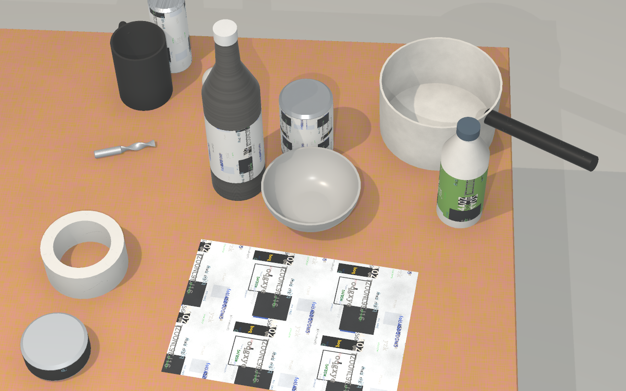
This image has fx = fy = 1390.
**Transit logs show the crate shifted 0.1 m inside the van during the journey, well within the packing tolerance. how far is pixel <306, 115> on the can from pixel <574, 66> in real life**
1.3 m

